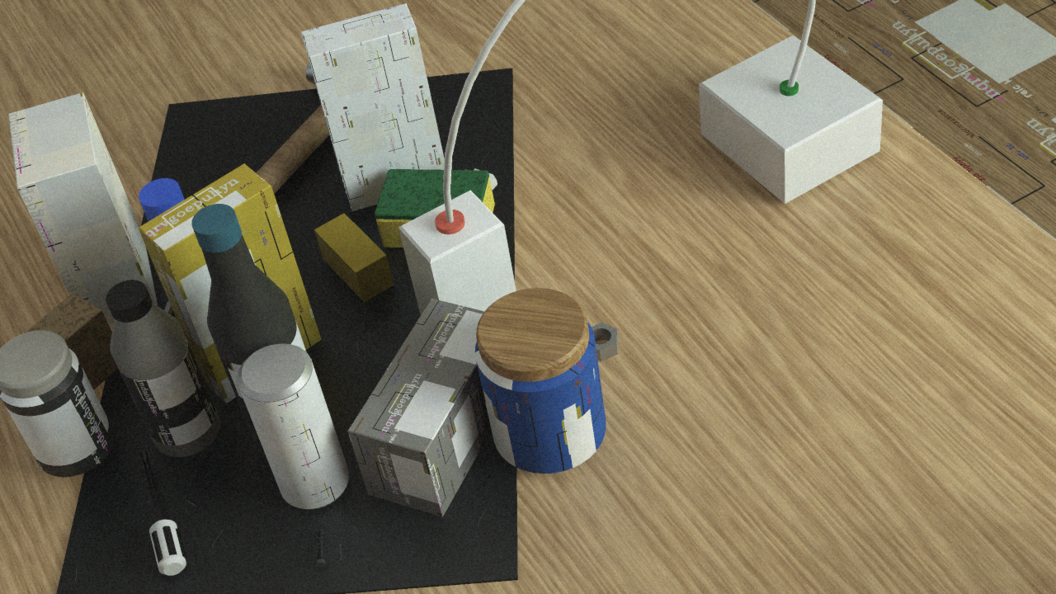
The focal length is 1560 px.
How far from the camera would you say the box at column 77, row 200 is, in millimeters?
approximately 1222 mm
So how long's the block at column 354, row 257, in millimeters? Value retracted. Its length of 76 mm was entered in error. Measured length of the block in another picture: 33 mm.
approximately 78 mm
